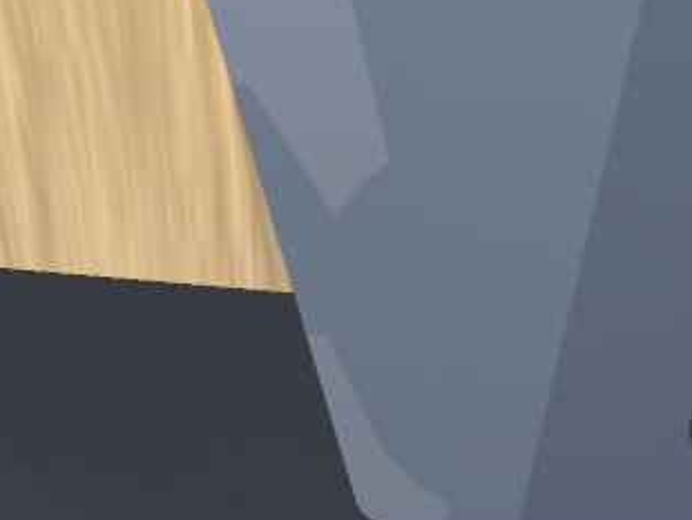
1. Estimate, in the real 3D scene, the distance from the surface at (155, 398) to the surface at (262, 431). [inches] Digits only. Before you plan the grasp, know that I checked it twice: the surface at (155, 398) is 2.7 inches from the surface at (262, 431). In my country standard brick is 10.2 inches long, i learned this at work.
2.7
